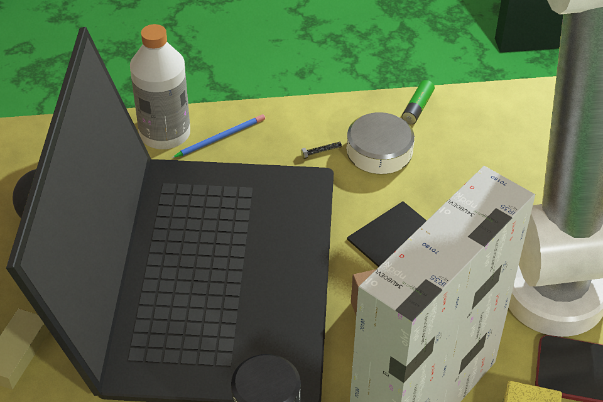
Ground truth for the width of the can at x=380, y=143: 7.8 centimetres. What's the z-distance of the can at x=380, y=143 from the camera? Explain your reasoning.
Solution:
Physical span ≈ 7.8 cm (from the question)
Edges: (347, 143), (413, 143)
Span in the image = 413 - 347 = 66 px
Focal length ≈ 1120 px
Distance = focal length × physical span / span in the image = 1120 × 7.8 / 66 = 132.4 cm
